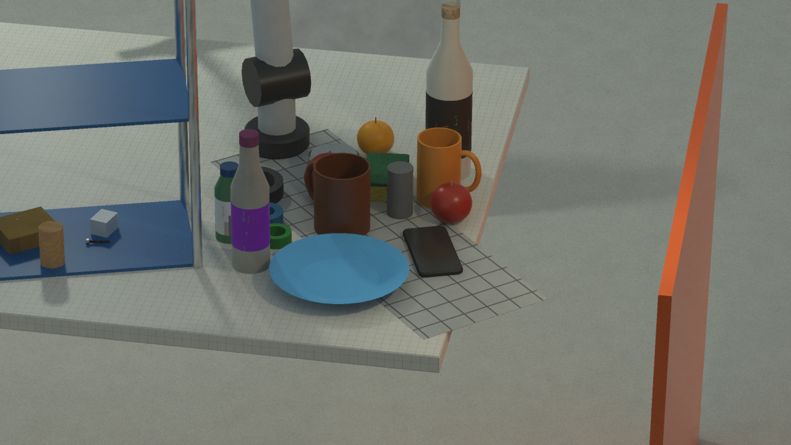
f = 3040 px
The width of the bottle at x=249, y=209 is 0.06 m.
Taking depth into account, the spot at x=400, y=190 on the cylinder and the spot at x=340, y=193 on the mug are 0.12 m apart.
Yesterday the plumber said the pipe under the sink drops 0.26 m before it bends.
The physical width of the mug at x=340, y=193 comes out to 0.1 m.
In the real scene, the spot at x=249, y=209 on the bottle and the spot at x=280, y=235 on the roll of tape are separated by 0.14 m, point to point.
